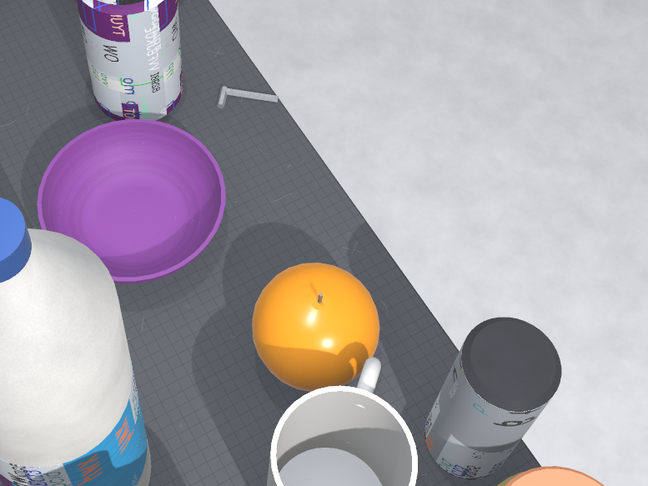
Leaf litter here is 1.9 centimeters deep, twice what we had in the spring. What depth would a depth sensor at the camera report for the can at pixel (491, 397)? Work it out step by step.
Real size ≈ 5.0 cm
Endpoints: (447, 377), (533, 420)
Size in pixels = √((533 − 447)² + (420 − 377)²) = 96 px
Focal length ≈ 1020 px
Depth = focal length × real size ÷ size in pixels = 1020 × 5.0 ÷ 96 = 53.1 cm
